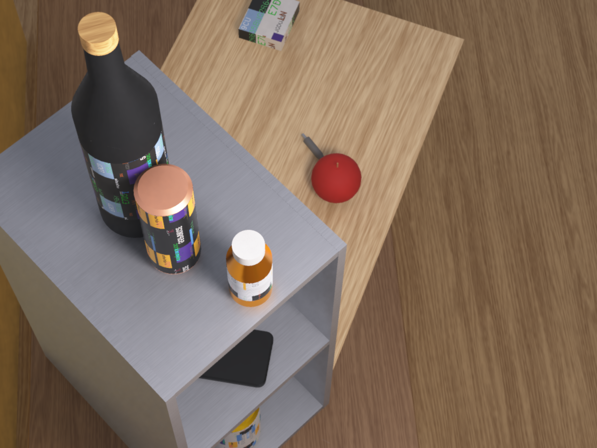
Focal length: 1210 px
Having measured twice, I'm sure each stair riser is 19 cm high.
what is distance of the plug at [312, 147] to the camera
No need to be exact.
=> About 182 cm.
